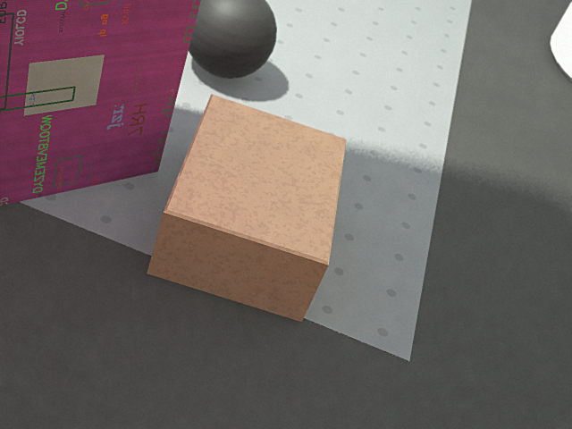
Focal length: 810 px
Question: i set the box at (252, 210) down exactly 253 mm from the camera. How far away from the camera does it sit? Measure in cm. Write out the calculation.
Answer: Distance from the camera = 25.3 cm (from the question)
Answer: 25.3 cm
